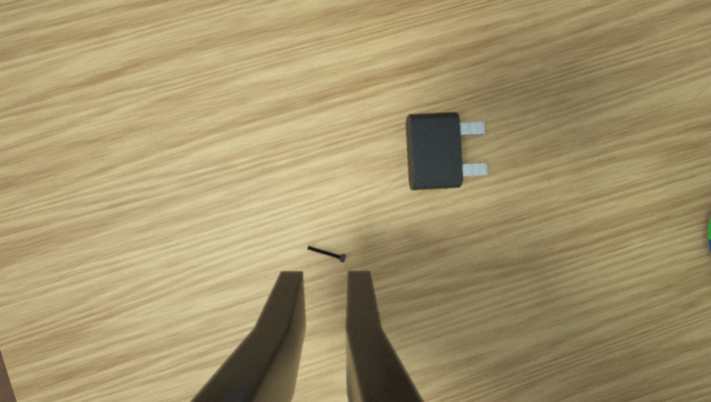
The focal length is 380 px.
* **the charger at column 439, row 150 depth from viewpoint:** 199 millimetres
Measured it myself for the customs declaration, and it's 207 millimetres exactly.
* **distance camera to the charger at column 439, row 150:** 207 millimetres
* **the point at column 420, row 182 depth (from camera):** 207 millimetres
